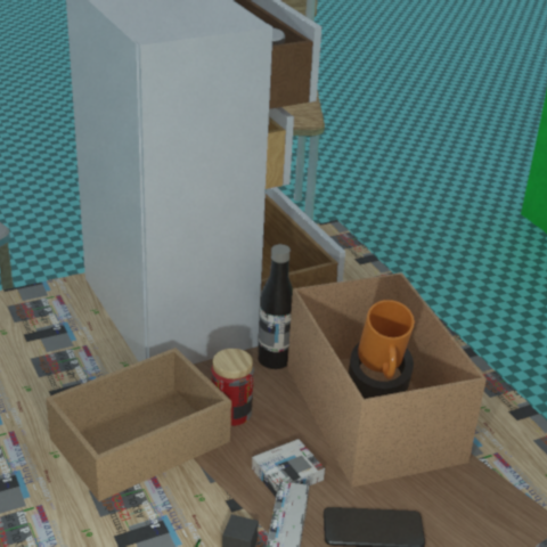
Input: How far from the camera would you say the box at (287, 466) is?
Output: 1.51 m
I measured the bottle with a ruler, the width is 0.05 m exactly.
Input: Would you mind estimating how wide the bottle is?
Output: 0.05 m
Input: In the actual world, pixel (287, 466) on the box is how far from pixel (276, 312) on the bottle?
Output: 0.27 m
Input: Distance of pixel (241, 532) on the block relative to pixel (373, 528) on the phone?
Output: 0.19 m
